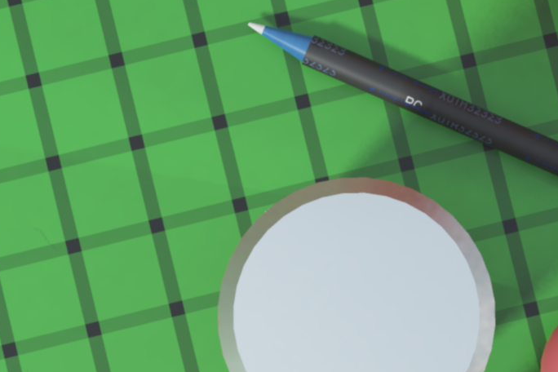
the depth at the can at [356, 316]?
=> I'd say 41.5 centimeters.
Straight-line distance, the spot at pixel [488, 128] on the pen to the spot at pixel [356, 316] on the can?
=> roughly 13.2 centimeters
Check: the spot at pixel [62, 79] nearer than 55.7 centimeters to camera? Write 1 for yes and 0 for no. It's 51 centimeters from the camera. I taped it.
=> 1
